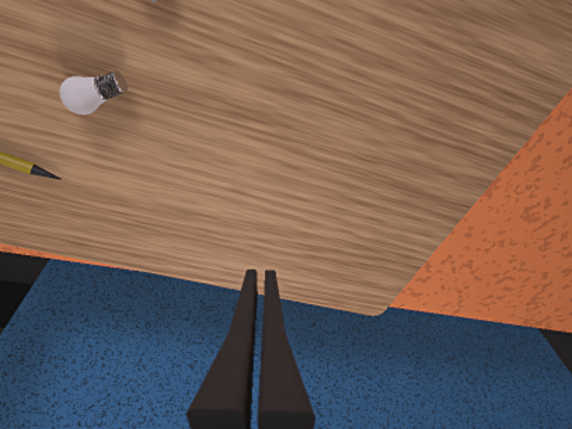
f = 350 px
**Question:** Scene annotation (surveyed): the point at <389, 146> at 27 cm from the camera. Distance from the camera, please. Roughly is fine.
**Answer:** 27 cm

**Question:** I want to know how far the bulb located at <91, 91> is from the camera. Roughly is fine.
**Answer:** 21 cm

